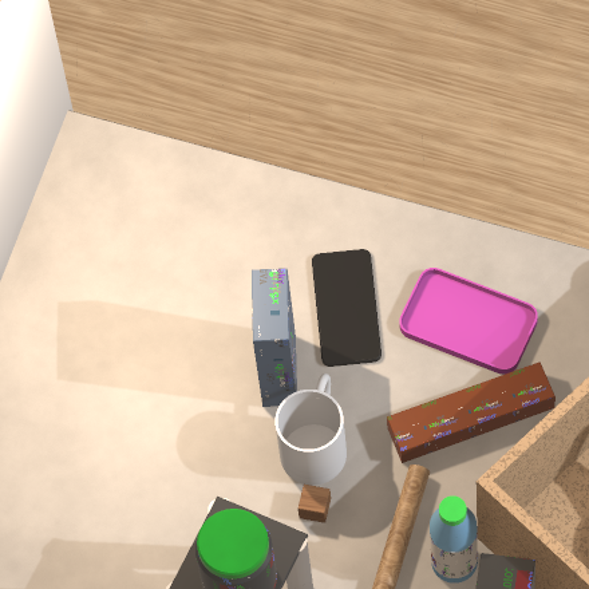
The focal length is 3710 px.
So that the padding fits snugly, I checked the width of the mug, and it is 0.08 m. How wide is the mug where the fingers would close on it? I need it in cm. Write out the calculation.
True span ≈ 8.0 cm (your figure)
No estimate is needed, so the answer is 8.0 cm.
